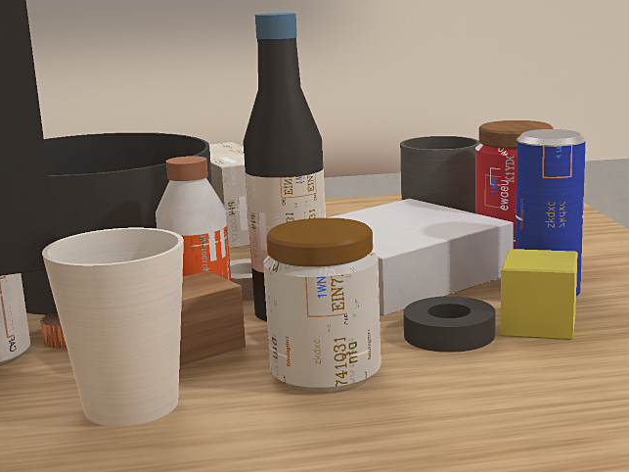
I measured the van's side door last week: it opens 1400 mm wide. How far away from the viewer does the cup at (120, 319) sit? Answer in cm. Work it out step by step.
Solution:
Physical size ~ 6.9 cm
Endpoints: (62, 327), (180, 327)
Size in the image = 180 - 62 = 118 px
Focal length ~ 990 px
Depth = focal length * physical size / size in the image = 990 * 6.9 / 118 = 57.9 cm
